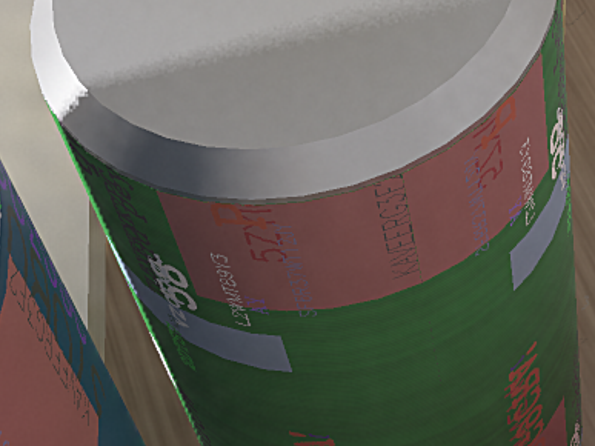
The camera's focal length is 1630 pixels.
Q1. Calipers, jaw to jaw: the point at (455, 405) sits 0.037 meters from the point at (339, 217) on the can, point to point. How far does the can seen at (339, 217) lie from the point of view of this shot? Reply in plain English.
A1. Depth: 0.136 meters.

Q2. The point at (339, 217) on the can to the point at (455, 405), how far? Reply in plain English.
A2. Based on your figure, 0.037 meters.

